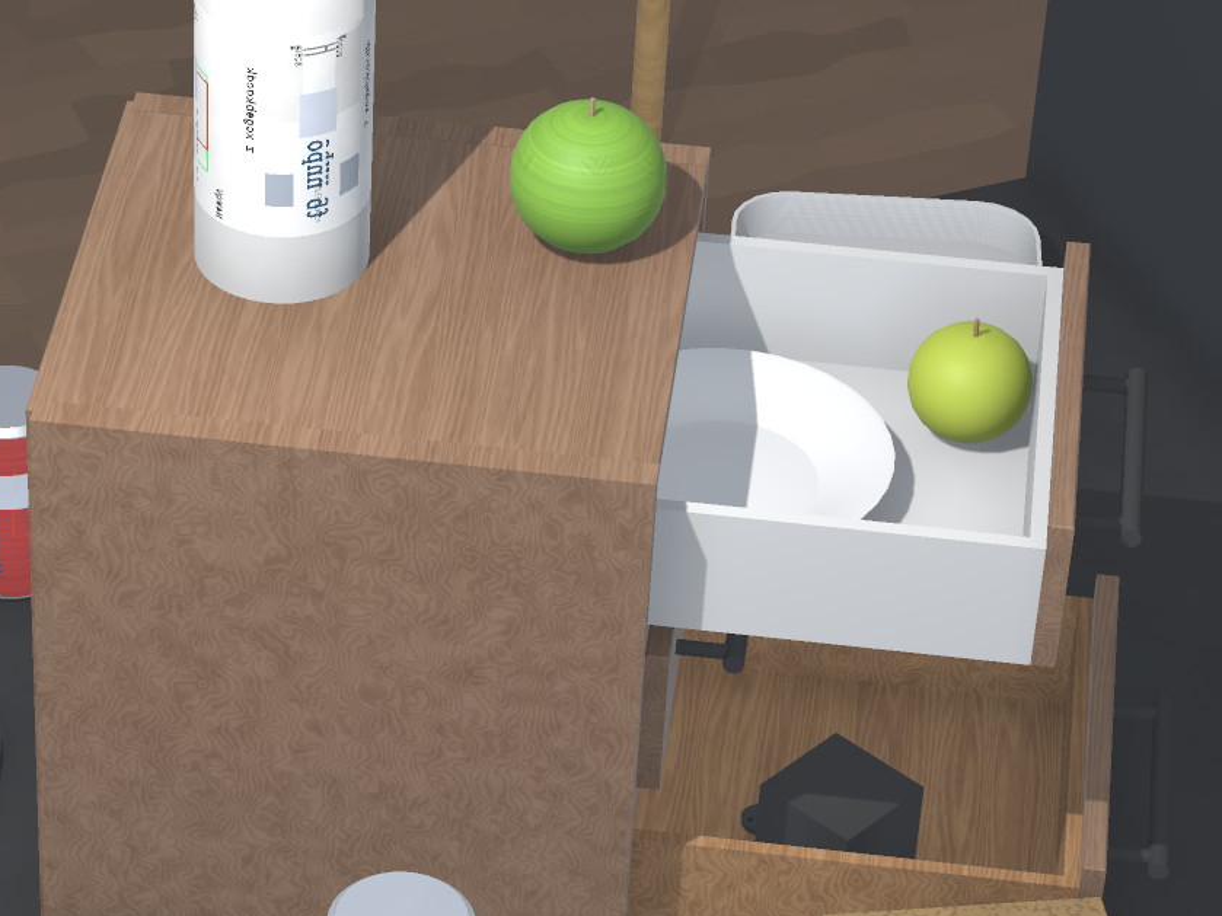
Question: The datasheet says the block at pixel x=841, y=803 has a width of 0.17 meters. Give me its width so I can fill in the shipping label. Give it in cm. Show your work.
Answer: Actual span ≈ 17.0 cm (from the question)
Answer: 17.0 cm
